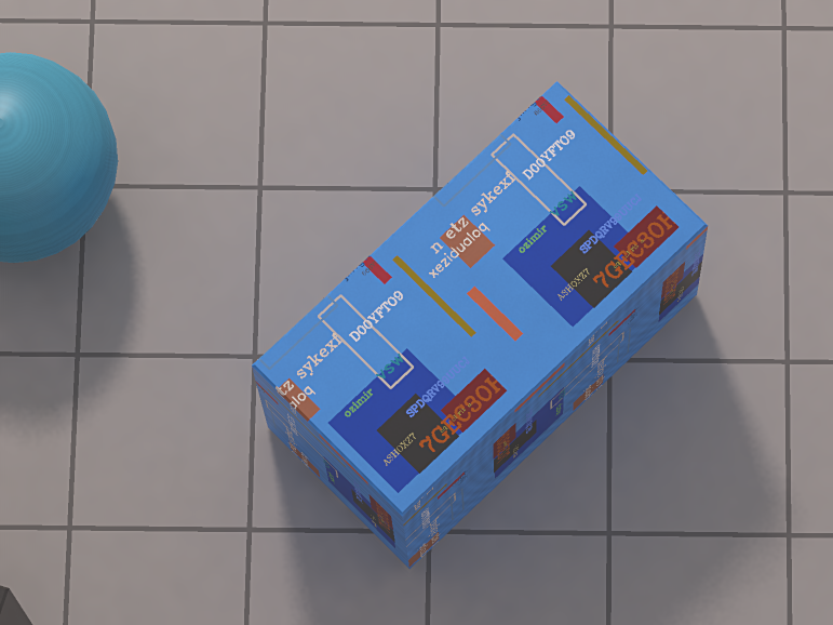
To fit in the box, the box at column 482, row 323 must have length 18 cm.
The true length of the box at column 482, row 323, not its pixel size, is 14.5 cm.
